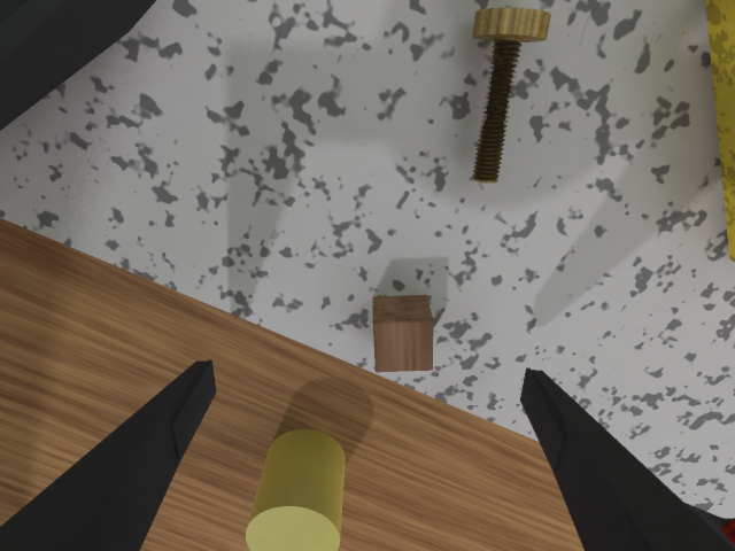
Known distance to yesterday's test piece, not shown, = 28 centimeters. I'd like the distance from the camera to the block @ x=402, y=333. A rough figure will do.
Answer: 14 centimeters
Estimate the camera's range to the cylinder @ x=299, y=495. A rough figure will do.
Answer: 16 centimeters
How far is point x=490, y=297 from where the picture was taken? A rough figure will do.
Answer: 16 centimeters
